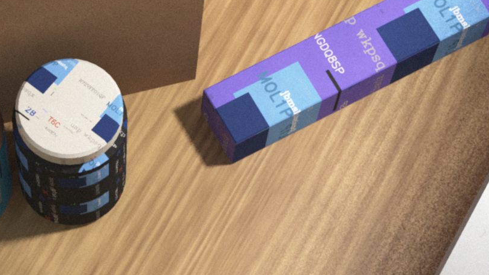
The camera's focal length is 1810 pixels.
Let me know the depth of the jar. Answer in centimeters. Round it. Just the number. 111
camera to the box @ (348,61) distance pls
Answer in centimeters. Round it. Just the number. 123
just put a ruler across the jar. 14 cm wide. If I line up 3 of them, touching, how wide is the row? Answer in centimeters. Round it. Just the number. 42
